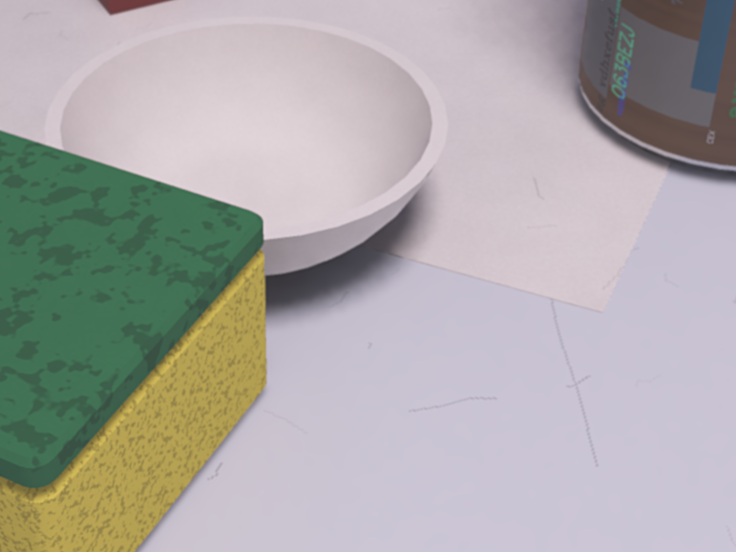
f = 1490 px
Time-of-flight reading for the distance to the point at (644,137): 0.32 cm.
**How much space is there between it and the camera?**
Roughly 0.32 m. The 0.32 cm figure must have the wrong number or unit.

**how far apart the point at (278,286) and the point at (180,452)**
0.06 m

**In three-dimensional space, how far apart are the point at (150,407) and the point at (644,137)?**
0.14 m

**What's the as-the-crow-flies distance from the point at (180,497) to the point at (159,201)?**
0.05 m

